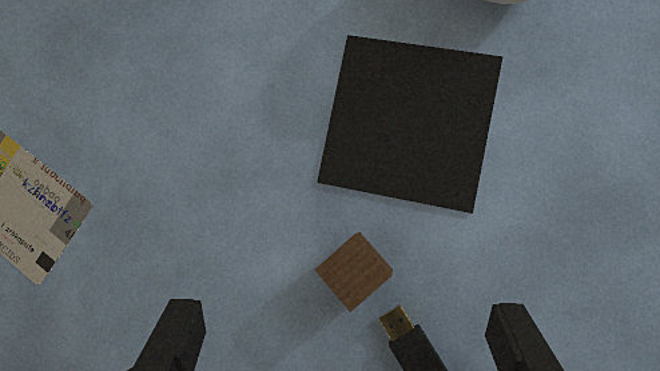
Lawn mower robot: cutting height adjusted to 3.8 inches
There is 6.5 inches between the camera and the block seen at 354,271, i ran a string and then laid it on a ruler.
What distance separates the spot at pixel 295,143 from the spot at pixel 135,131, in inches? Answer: 3 inches
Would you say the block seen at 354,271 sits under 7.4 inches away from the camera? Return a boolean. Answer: true
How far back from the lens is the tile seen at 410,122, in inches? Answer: 7.2 inches
